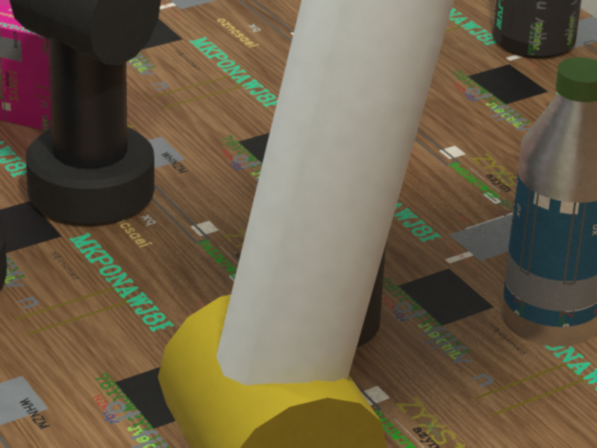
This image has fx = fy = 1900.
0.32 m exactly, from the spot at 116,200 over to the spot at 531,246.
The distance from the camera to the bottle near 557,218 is 1.25 m.
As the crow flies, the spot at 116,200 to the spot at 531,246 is 0.32 m.
